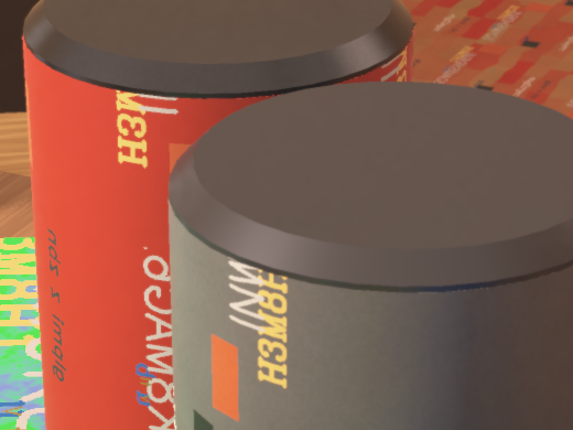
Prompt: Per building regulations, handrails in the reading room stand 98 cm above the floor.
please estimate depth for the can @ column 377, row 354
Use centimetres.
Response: The can @ column 377, row 354 sits about 31.1 cm away.

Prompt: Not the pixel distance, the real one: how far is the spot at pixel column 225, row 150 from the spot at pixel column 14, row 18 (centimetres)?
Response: ~244.2 cm

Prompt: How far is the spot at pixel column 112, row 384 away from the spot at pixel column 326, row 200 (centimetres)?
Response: That's roughly 9.6 cm.

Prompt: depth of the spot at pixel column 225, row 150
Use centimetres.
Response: About 34.1 cm from the camera.

